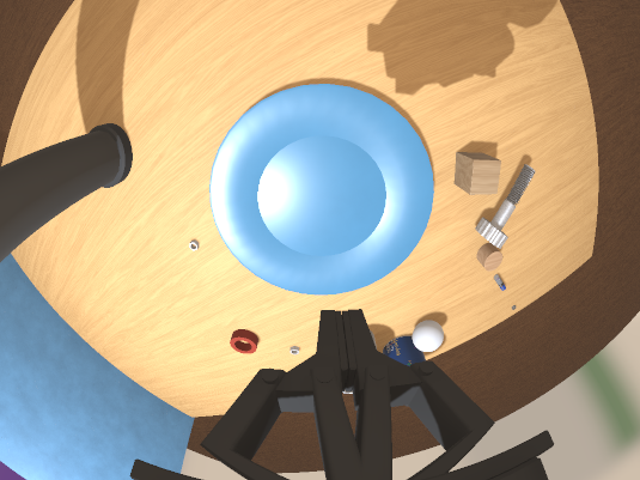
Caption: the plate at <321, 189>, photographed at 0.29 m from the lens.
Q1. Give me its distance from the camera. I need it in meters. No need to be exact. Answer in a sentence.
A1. It's 0.29 m.

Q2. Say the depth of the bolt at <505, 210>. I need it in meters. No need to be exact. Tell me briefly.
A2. 0.27 m from the camera.

